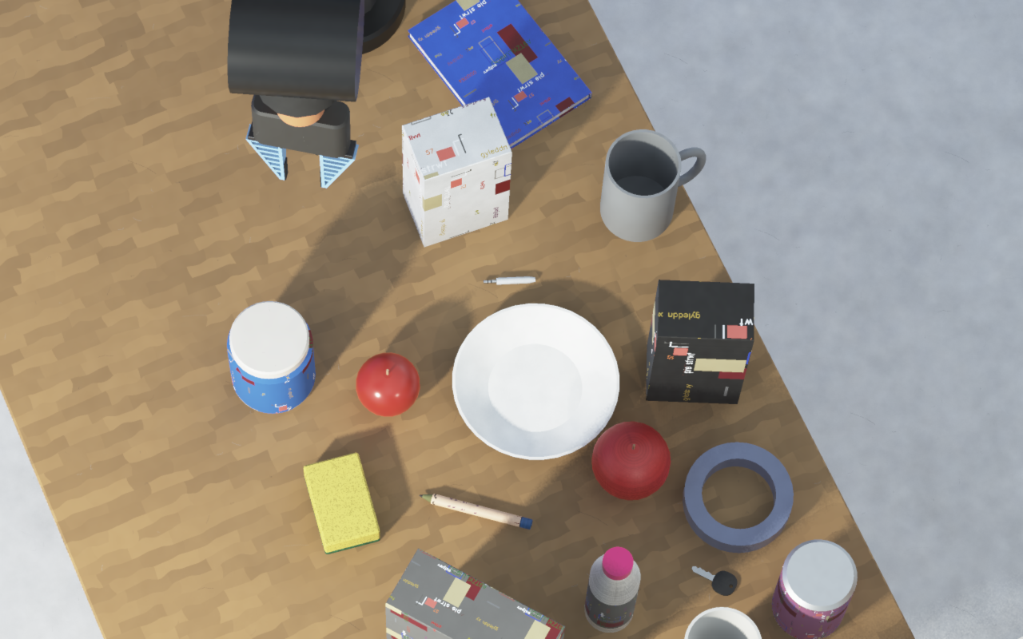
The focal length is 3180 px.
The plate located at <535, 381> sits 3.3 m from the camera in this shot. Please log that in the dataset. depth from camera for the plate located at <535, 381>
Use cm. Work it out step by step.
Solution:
Distance from the camera ≈ 330.0 cm (from the question)
So the depth is 330.0 cm.
